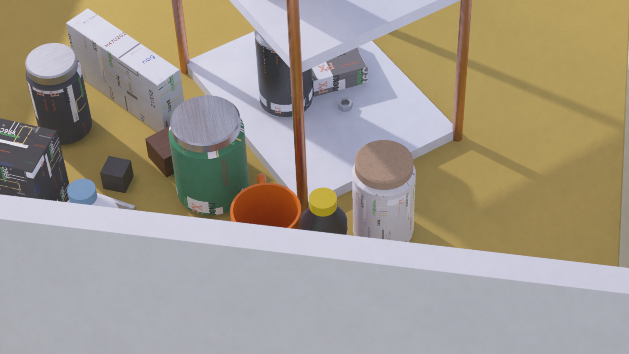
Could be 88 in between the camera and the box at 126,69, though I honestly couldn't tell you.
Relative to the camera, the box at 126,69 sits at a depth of 69.4 in.
